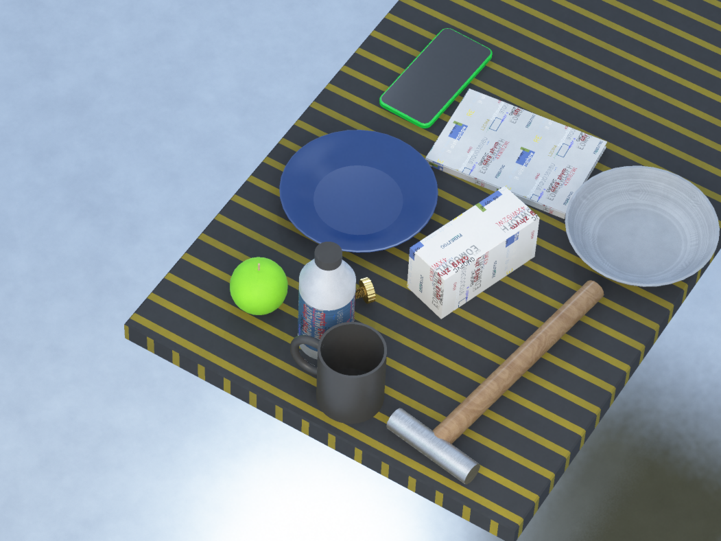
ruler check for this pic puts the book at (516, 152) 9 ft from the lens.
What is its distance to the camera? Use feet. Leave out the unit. 9
